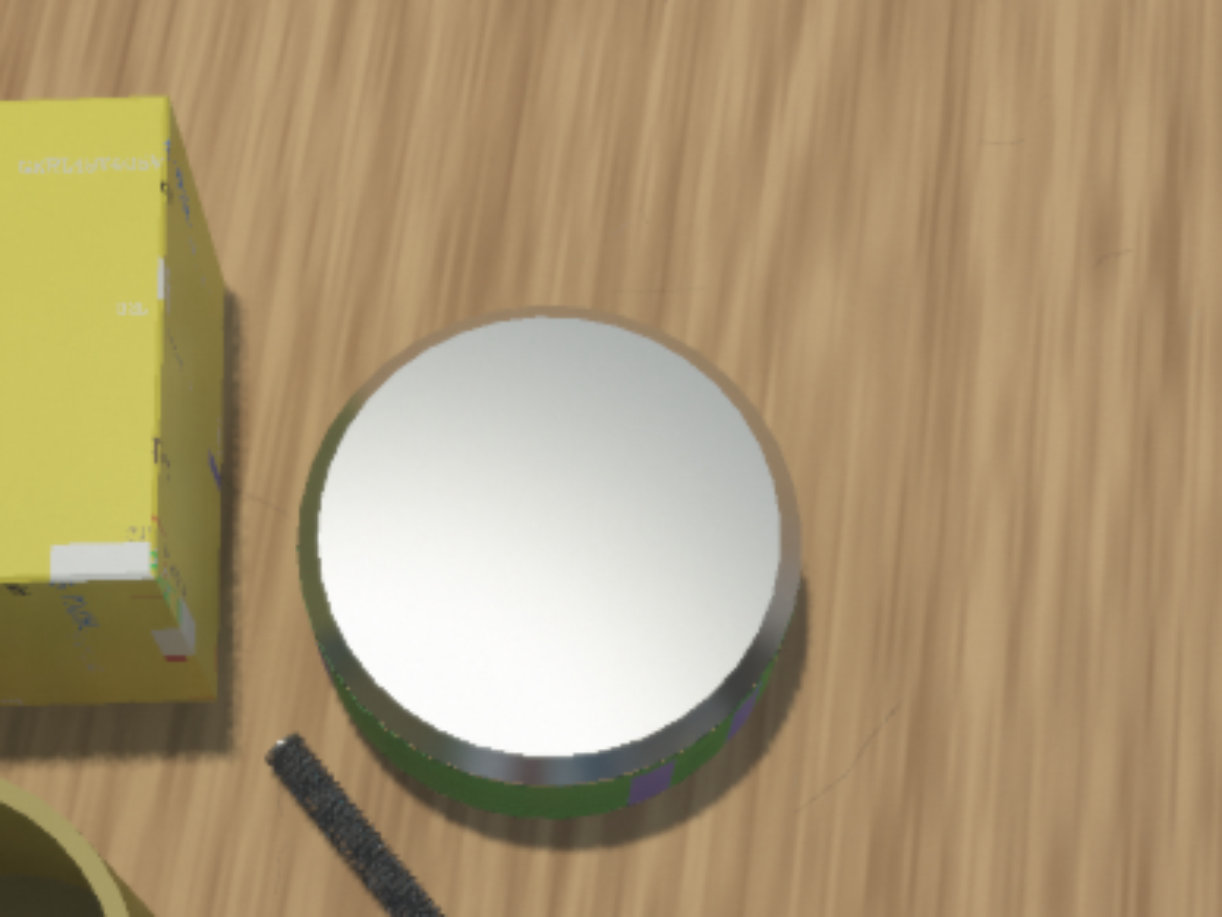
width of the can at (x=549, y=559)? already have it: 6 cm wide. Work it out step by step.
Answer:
Physical span ≈ 6.0 cm (given)
Answer: 6.0 cm
